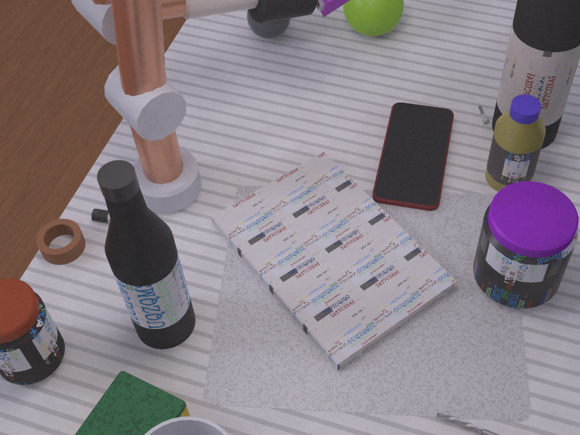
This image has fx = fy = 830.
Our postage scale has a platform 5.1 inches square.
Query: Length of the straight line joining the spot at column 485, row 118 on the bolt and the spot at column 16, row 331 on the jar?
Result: 22.5 inches
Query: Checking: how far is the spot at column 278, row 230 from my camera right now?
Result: 34.8 inches
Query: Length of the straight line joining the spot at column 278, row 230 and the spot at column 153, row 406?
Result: 9.3 inches
